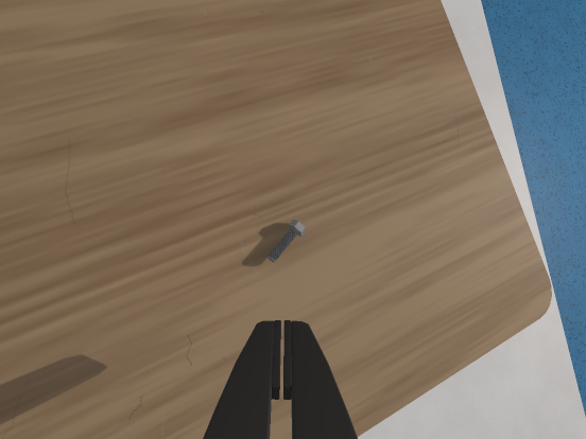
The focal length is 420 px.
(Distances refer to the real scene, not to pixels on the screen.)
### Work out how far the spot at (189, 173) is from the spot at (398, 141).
3.8 inches.

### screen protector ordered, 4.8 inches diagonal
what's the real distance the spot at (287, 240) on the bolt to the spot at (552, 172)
52.3 inches.

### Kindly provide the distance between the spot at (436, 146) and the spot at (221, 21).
4.4 inches.

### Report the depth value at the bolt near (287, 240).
6.5 inches.

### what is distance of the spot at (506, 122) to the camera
8.8 inches.

